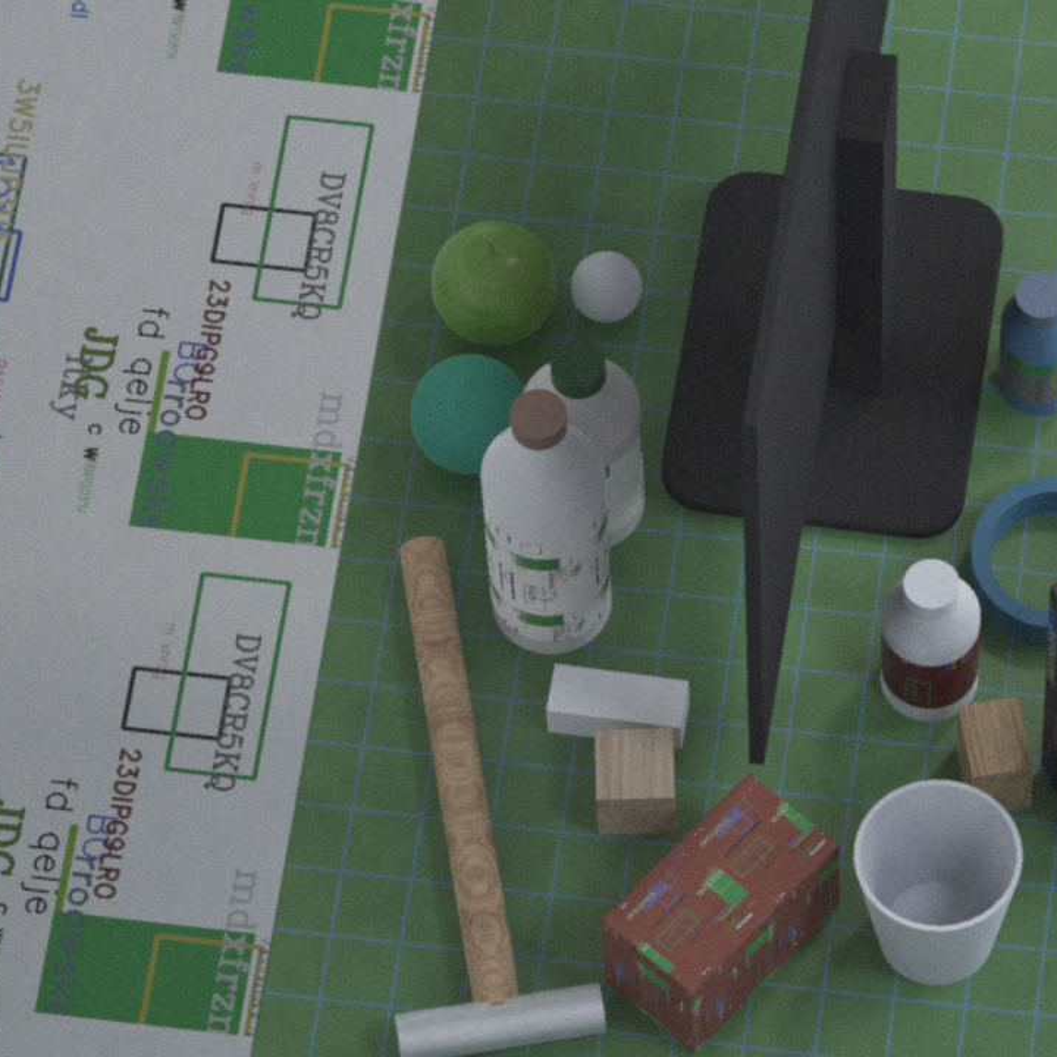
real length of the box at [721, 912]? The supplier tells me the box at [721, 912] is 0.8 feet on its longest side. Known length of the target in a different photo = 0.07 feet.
0.8 feet end to end.
